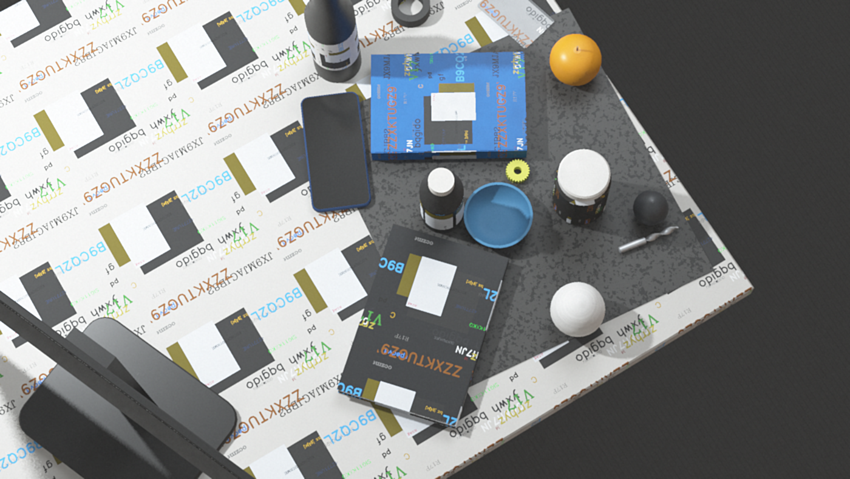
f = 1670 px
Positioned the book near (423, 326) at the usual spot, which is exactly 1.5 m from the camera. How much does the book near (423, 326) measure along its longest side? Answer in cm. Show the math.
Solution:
Distance from the camera = 150.0 cm (from the question)
Endpoints: (396, 410), (449, 241)
Size in pixels = sqrt((449 - 396)**2 + (410 - 241)**2) = 177 px
Real size = distance from the camera * size in pixels / focal length = 150.0 * 177 / 1670 = 15.9 cm
